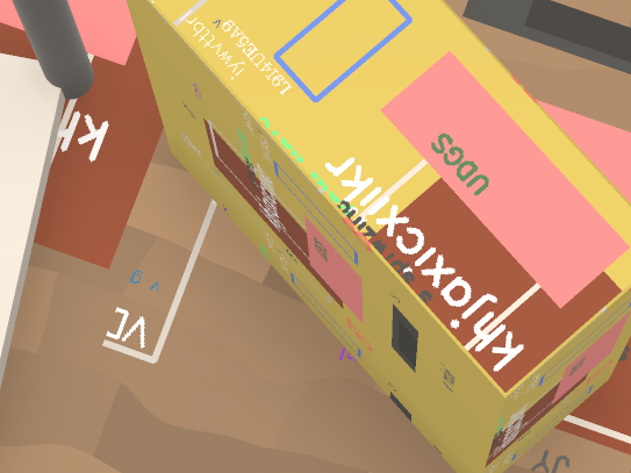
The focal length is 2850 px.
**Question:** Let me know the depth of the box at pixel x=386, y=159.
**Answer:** 0.755 m.

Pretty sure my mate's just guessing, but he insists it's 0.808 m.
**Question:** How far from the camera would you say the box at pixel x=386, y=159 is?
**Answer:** 0.755 m.

